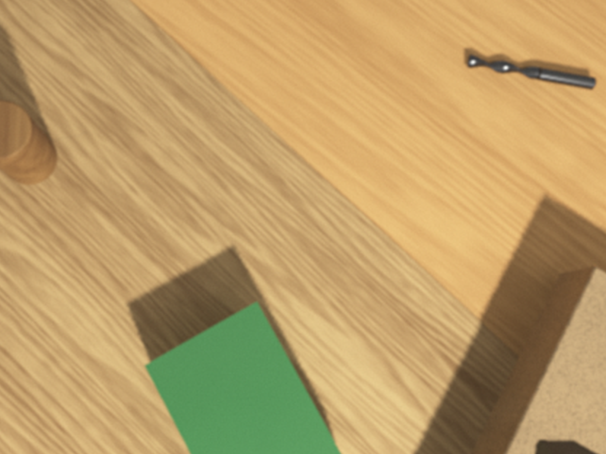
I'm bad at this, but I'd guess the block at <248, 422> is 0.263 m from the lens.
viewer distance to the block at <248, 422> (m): 0.316
